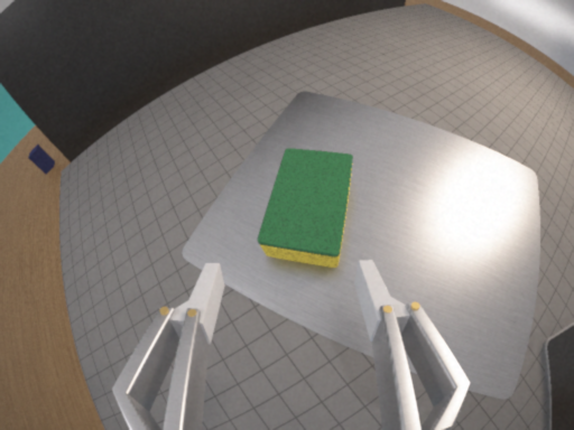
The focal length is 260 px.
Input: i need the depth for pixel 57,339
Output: 101 centimetres
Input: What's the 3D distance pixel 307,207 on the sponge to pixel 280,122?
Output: 17.3 centimetres
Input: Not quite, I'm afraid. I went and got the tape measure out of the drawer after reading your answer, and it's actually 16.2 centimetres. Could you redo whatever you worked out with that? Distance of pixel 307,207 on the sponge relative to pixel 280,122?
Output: 16.2 centimetres
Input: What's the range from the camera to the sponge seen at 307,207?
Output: 22.3 centimetres
